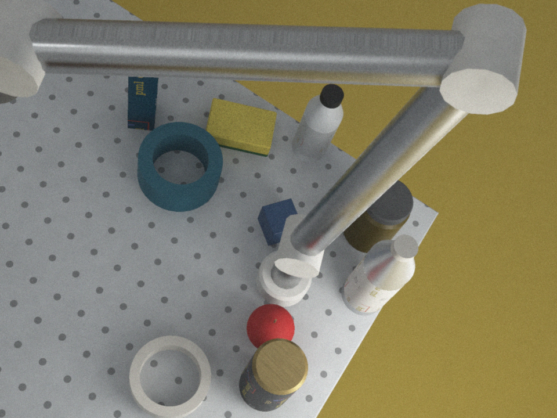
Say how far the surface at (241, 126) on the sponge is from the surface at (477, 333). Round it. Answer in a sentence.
Measured in 3D, the distance from the surface at (241, 126) on the sponge to the surface at (477, 333) is 95 cm.
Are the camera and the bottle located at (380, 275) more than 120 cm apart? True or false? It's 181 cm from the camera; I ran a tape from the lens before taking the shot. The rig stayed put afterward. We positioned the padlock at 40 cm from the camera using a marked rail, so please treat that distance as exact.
True
